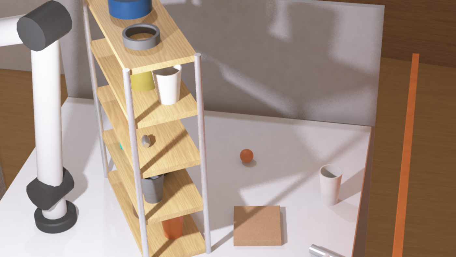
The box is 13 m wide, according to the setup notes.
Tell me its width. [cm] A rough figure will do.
13 m can't be right. It looks like about 13 centimetres.
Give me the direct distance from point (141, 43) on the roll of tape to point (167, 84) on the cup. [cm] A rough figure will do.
around 12 centimetres
